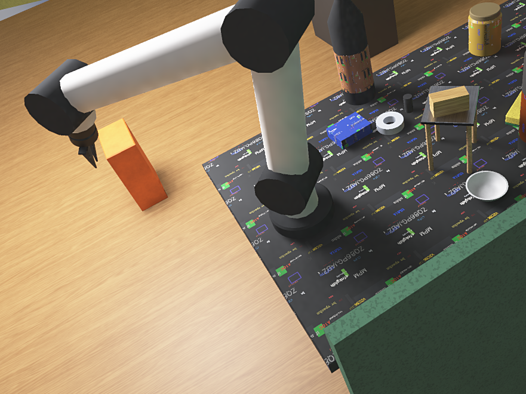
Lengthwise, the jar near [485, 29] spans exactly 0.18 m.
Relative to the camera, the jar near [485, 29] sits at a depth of 1.66 m.
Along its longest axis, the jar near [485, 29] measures 0.18 m.
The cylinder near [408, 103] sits 1.59 m from the camera.
